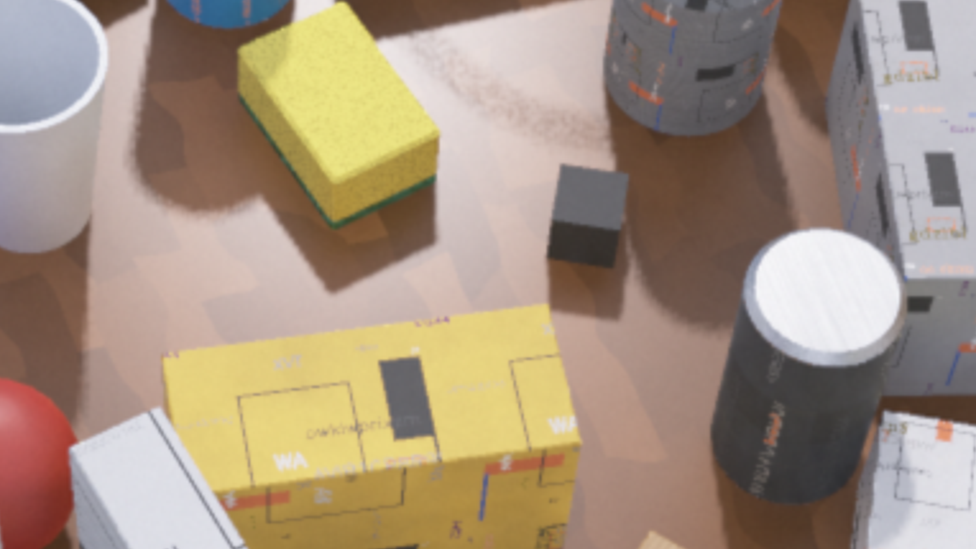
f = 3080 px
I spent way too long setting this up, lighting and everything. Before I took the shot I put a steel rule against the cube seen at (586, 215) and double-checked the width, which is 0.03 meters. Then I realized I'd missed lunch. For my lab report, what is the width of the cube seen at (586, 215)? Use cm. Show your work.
Actual span = 3.0 cm (from the question)
No estimate is needed, so the answer is 3.0 cm.
